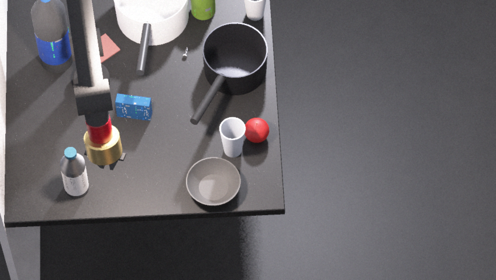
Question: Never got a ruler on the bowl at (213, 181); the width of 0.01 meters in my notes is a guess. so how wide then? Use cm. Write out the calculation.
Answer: Depth ≈ 463.8 cm
Edge pixels: (186, 181), (240, 181)
Span in the image = 240 - 186 = 54 px
Focal length ≈ 1820 px
Actual span = depth × span in the image / focal length = 463.8 × 54 / 1820 = 13.8 cm
